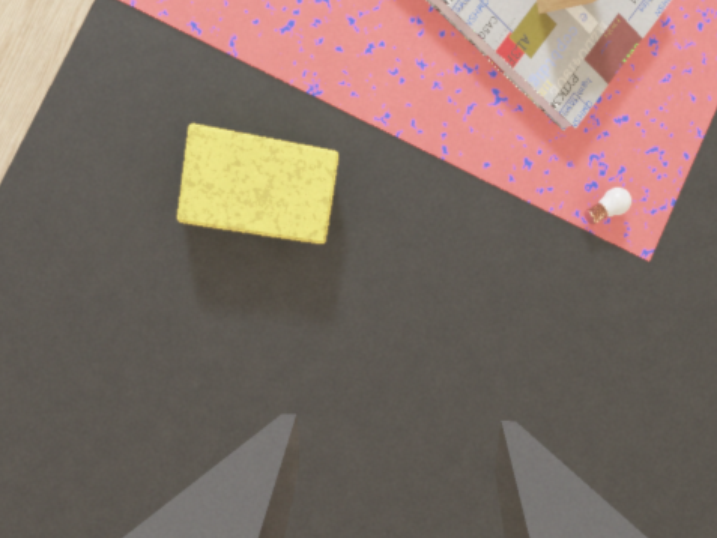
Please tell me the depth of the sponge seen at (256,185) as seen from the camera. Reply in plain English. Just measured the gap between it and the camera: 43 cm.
The sponge seen at (256,185) has a depth from the camera of 43 cm.
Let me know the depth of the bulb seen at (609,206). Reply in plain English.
The camera depth at the bulb seen at (609,206) is 50.2 cm.
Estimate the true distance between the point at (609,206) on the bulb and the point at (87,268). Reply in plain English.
A straight line from the point at (609,206) on the bulb to the point at (87,268) would be 39.3 cm long.
